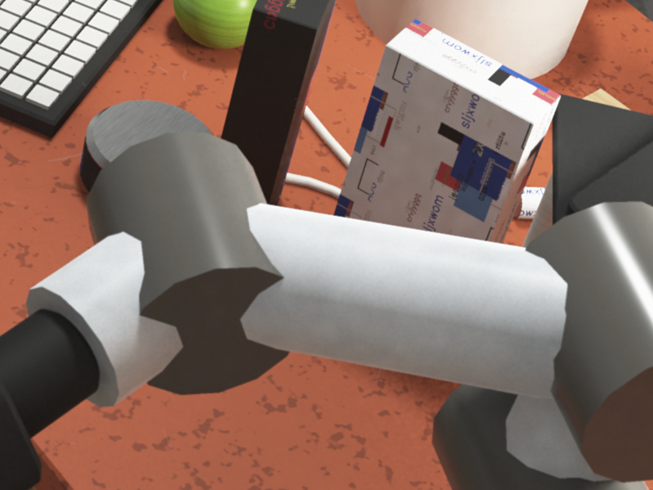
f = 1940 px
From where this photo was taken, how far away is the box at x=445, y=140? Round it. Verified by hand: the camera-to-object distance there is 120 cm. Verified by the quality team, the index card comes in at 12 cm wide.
120 cm
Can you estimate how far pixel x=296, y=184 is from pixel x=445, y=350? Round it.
Approximately 51 cm
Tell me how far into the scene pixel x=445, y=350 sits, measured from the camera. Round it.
Approximately 89 cm
